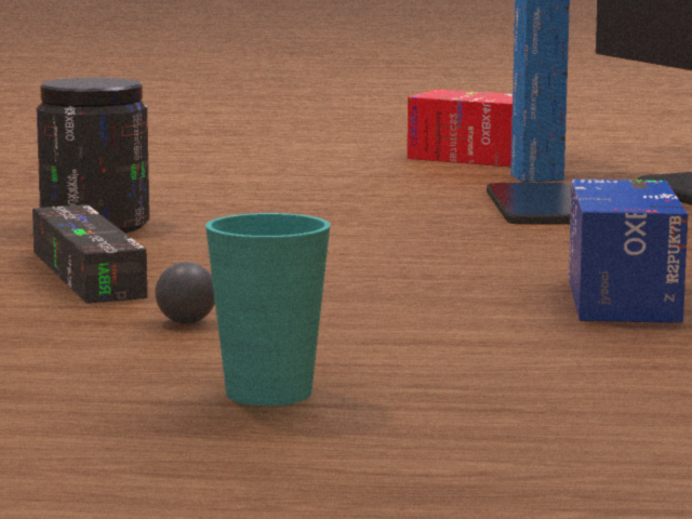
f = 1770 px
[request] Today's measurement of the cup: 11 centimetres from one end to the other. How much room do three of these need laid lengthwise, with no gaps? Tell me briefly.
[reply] Going by the figure you gave, it's 33 centimetres.
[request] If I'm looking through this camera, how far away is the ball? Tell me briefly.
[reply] The depth is 111.3 centimetres.
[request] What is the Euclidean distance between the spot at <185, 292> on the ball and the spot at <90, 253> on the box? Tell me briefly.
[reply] I get 10.1 centimetres.
